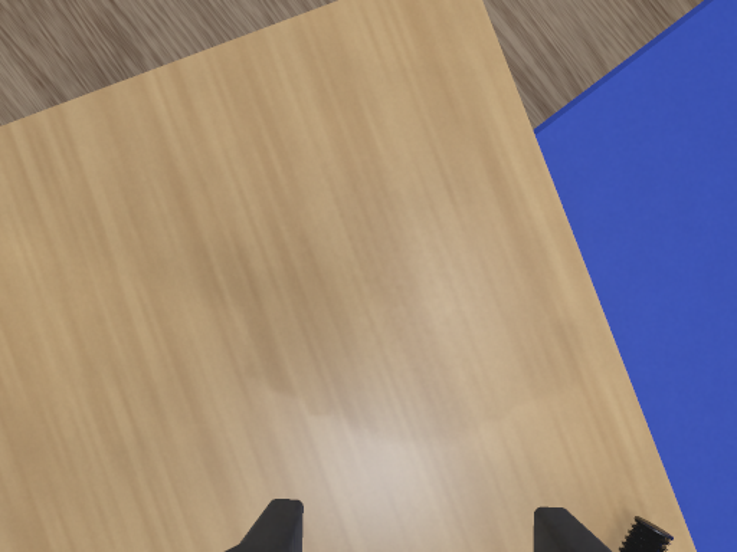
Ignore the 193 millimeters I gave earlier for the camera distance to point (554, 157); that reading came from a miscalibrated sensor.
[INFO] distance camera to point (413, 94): 226 millimeters
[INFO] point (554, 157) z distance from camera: 227 millimeters
